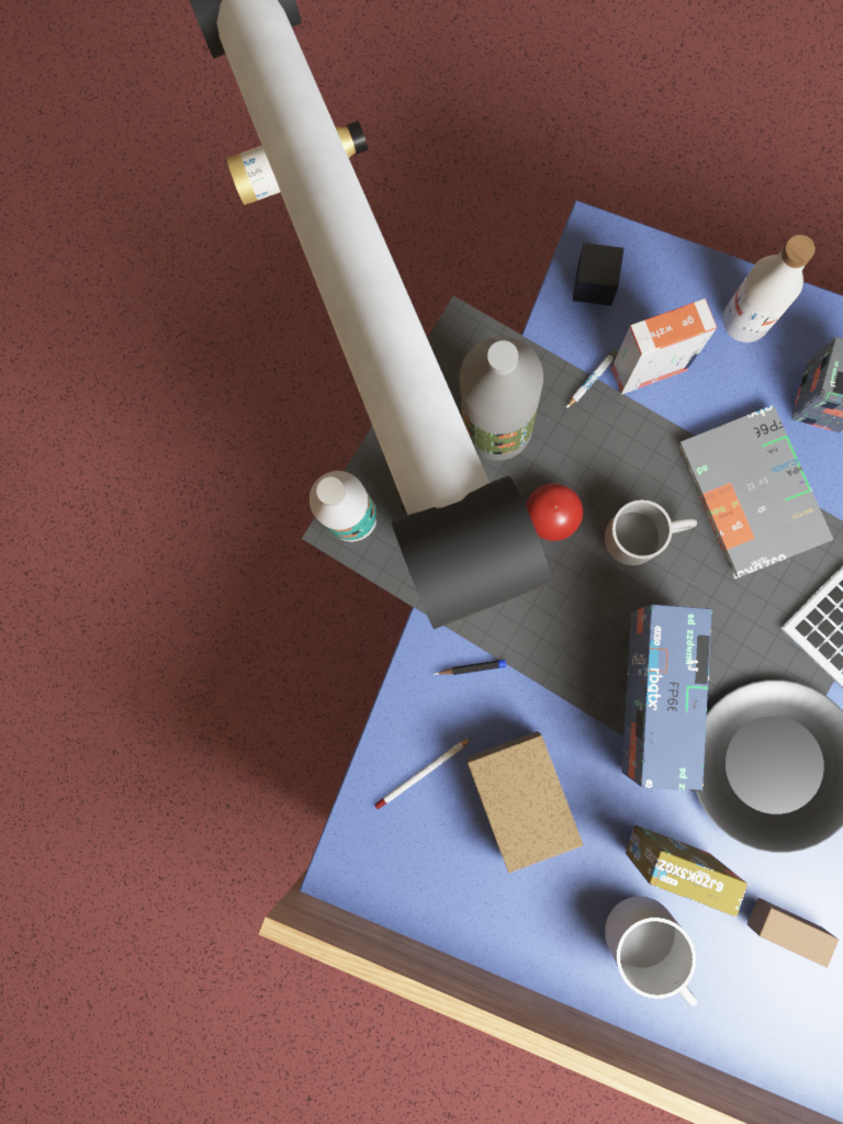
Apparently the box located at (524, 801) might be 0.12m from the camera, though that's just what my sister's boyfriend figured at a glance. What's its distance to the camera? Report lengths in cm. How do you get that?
Physical size: about 8.9 cm
Opposite edges: (488, 815), (561, 788)
Apparent size = sqrt((561 - 488)^2 + (815 - 788)^2) = 78 px
Focal length: about 1080 px
Distance = focal length * physical size / apparent size = 1080 * 8.9 / 78 = 123.2 cm
